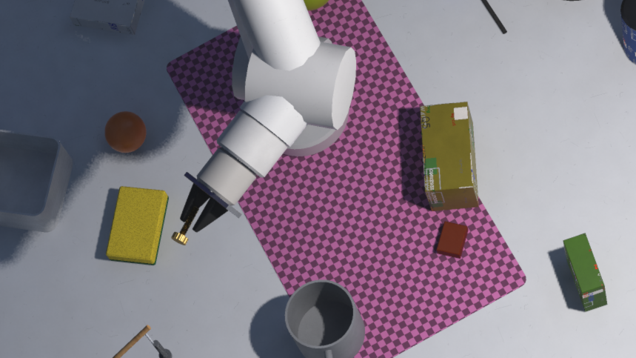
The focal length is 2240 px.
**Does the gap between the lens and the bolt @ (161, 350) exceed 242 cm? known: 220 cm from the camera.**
No

